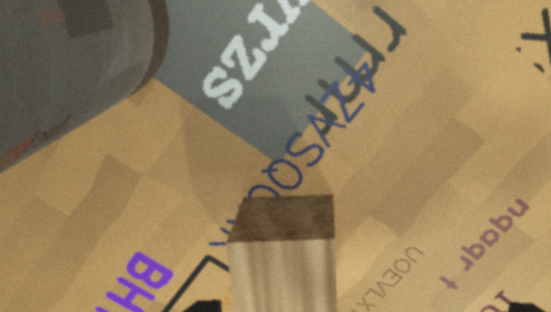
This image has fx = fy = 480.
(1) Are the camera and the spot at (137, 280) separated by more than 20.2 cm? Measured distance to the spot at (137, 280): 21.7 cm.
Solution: yes
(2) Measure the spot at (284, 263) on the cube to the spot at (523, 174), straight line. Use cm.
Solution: 10.3 cm
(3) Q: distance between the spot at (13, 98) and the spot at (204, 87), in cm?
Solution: 9.4 cm
